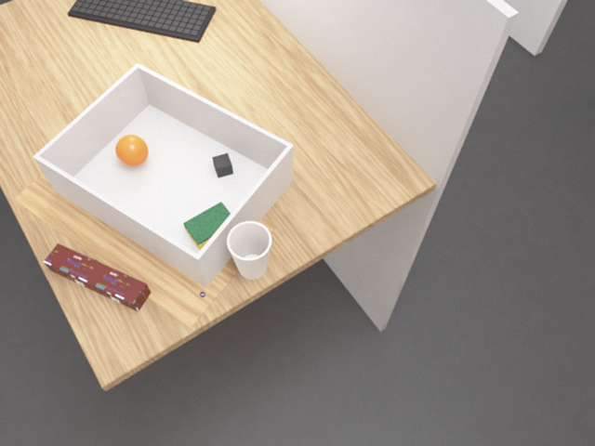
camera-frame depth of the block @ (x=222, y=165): 118 cm
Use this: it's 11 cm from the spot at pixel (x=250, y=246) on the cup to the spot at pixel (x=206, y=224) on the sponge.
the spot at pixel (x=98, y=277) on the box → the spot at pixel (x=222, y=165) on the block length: 36 cm
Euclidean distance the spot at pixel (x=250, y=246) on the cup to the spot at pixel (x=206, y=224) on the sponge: 11 cm
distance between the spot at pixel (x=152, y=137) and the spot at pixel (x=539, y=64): 229 cm
